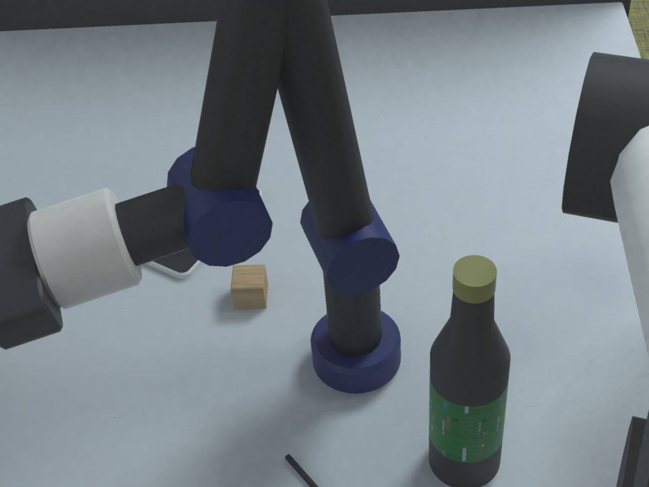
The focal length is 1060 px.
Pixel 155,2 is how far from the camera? 53.5 inches
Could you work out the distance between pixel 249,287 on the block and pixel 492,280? 13.3 inches
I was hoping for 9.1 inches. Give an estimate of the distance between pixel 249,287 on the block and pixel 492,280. 13.3 inches
